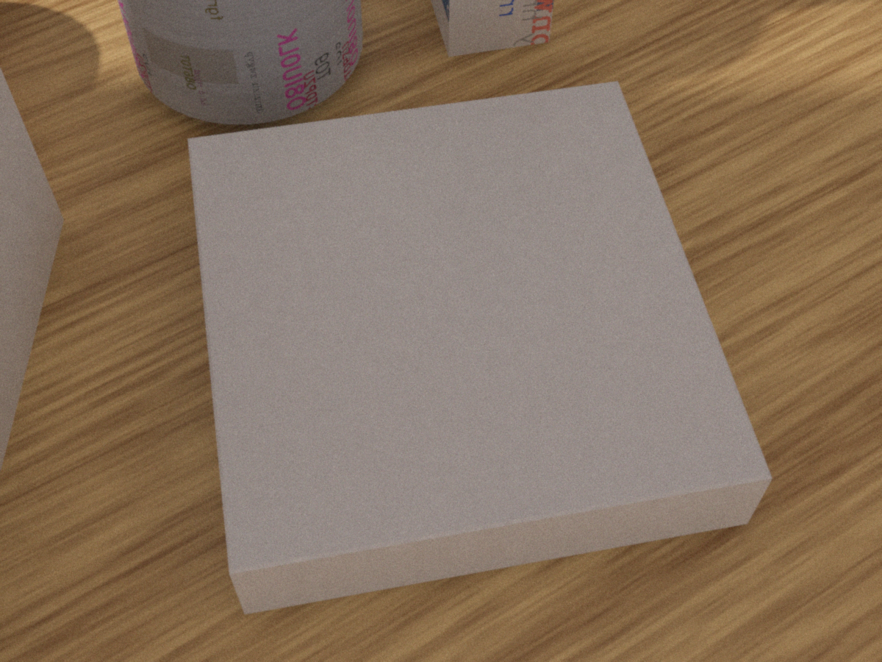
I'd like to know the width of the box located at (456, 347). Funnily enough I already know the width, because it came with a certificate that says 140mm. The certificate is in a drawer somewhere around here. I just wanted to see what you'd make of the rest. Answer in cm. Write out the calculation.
Actual size = 14.0 cm (from the question)
No estimate is needed, so the answer is 14.0 cm.
